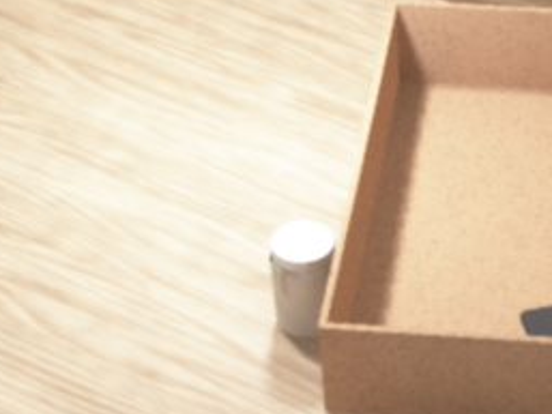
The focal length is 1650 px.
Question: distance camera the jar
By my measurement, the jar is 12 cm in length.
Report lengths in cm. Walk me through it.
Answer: Physical span ~ 12.0 cm, as given
Edges: (290, 332), (306, 222)
Apparent span = sqrt((306 - 290)**2 + (332 - 222)**2) = 111 px
Depth = focal length * physical span / apparent span = 1650 * 12.0 / 111 = 178.4 cm
